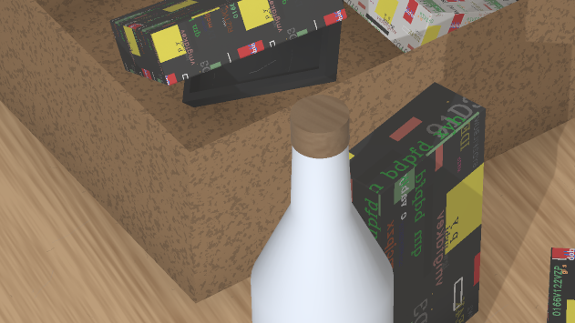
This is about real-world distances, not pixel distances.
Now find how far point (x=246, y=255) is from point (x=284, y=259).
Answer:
0.3 m.
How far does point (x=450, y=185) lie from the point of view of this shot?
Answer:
1.6 m.
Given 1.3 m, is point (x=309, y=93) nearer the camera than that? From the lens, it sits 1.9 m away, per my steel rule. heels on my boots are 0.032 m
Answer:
No.
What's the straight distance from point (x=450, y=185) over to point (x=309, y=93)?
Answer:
0.3 m.
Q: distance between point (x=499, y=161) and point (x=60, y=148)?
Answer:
0.3 m.
